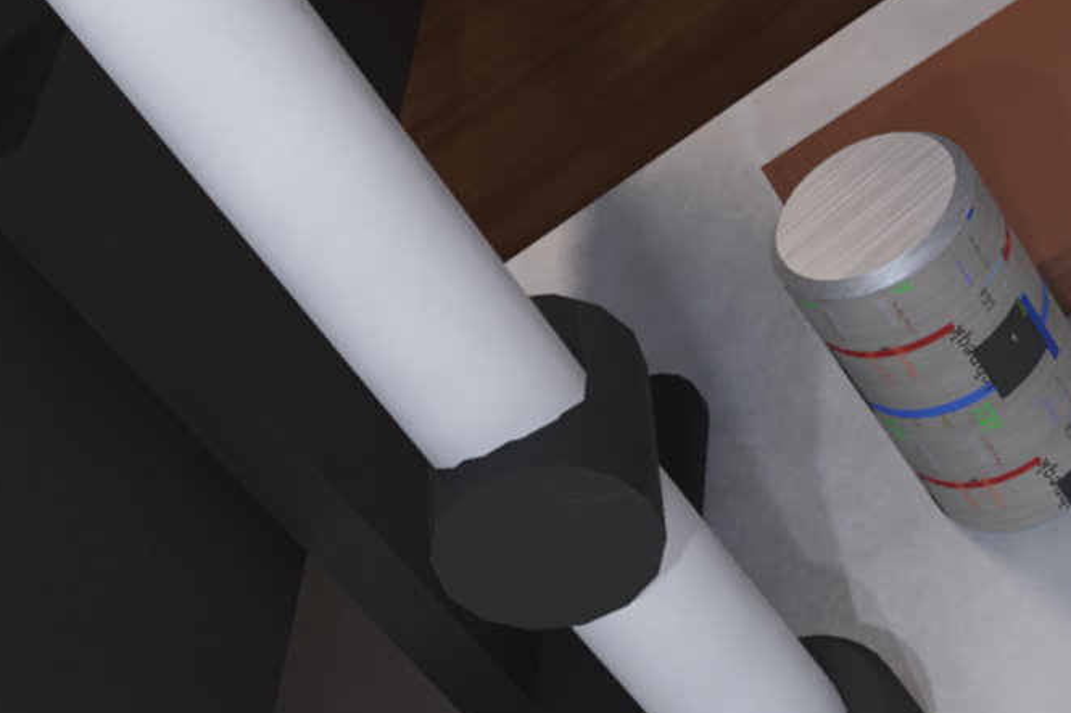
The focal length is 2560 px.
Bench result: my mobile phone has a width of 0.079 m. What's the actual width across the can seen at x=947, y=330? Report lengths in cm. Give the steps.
Depth ≈ 76.1 cm
Endpoints: (857, 389), (1040, 277)
Size in pixels = √((1040 - 857)² + (389 - 277)²) = 215 px
Real size = depth · size in pixels / focal length = 76.1 · 215 / 2560 = 6.4 cm
